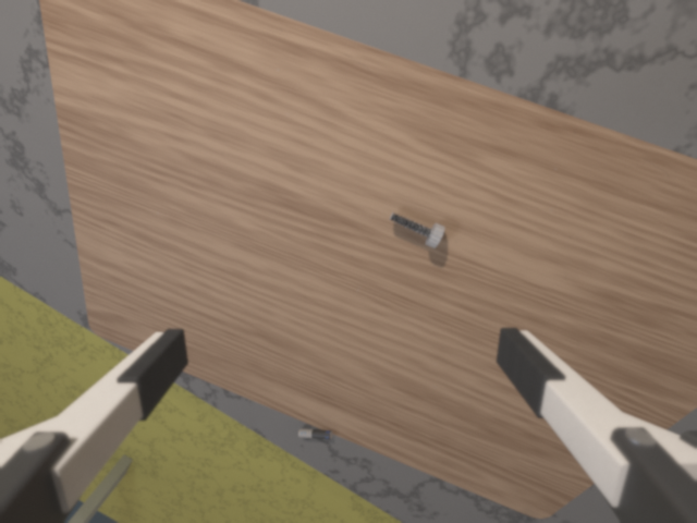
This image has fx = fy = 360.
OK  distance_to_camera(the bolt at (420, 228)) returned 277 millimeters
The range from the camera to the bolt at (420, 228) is 277 millimeters.
